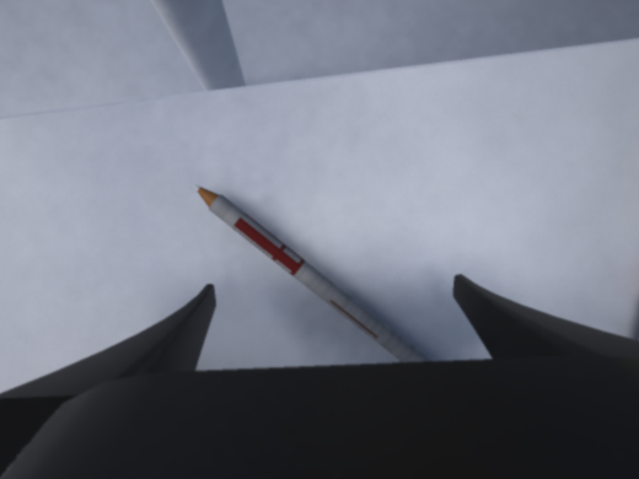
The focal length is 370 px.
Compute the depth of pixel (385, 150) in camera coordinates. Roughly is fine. 16 centimeters
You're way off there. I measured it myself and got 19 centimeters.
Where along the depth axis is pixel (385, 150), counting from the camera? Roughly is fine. 19 centimeters
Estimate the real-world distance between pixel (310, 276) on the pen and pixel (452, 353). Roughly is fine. 9 centimeters
